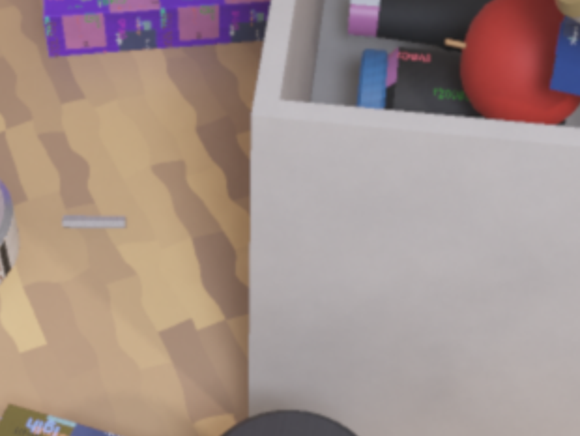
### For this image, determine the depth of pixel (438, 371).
572 mm.

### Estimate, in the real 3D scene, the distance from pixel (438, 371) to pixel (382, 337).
34 mm.

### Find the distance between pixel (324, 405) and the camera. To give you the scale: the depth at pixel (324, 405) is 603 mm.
603 mm.

